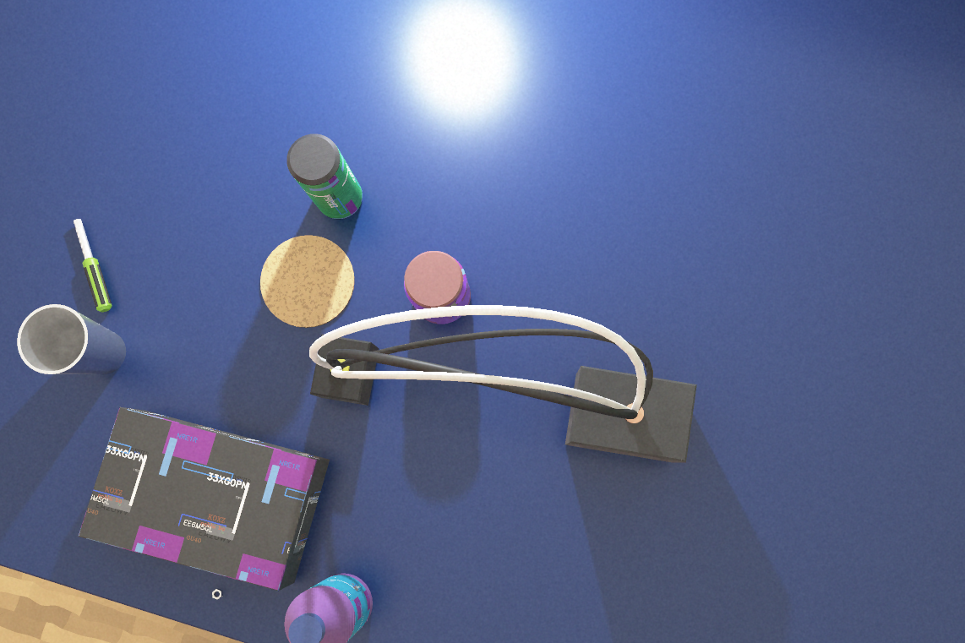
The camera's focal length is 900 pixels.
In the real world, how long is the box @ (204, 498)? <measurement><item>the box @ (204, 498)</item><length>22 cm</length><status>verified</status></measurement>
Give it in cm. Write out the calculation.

True span = 22.0 cm (as stated)
Answer: 22.0 cm
